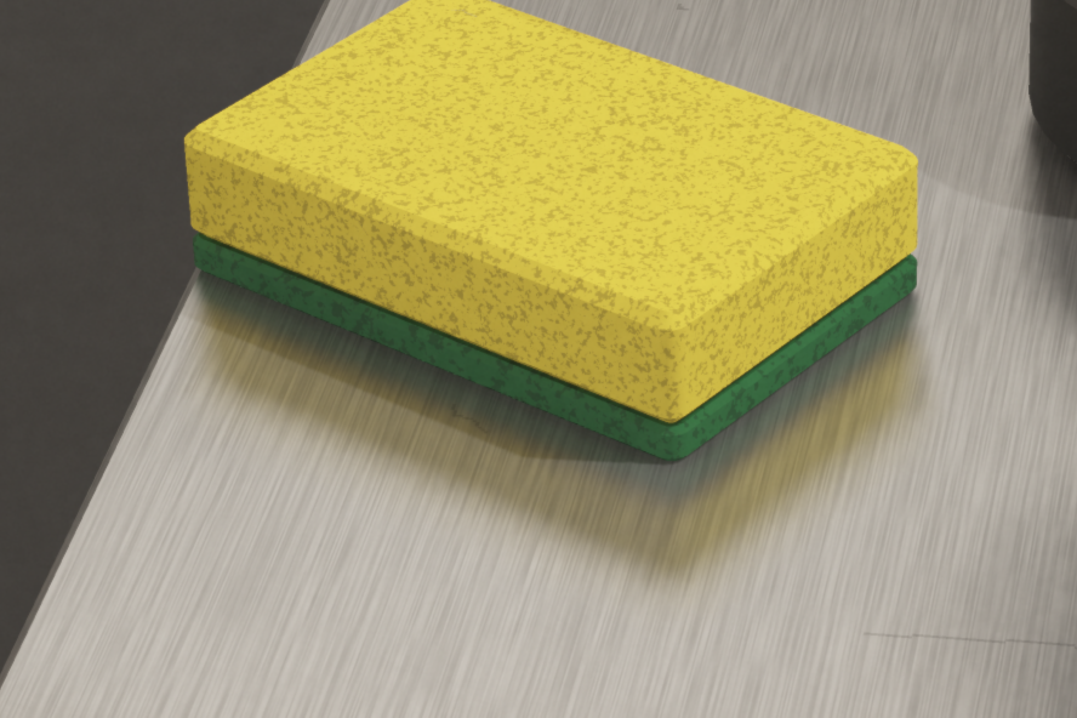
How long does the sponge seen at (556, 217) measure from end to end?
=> My estimate is 10.3 cm.
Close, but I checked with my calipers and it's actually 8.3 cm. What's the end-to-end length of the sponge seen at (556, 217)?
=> 8.3 cm end to end.
